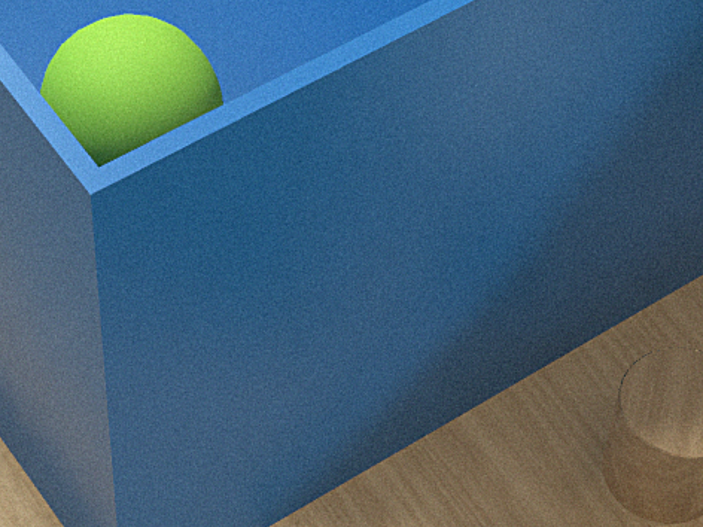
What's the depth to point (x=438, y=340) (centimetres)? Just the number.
76.5
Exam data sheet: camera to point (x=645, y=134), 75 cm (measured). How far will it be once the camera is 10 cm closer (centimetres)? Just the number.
65
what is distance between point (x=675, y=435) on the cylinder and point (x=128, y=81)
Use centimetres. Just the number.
21.9
